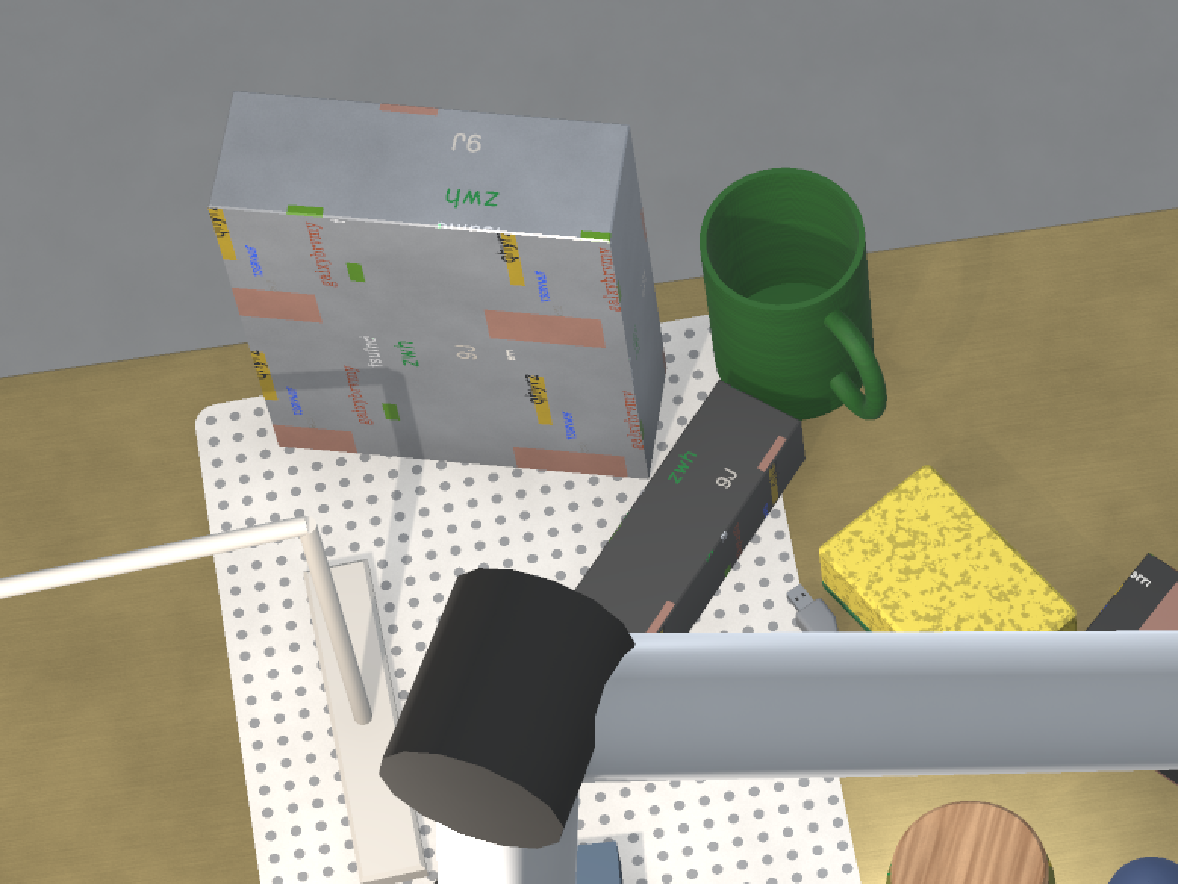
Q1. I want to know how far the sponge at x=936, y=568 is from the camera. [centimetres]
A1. 233 centimeters.

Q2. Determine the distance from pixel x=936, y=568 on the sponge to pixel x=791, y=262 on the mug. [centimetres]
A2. 18 centimeters.

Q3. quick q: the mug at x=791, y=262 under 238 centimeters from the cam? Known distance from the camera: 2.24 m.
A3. Yep.

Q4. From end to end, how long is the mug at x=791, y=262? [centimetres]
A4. 11 centimeters.

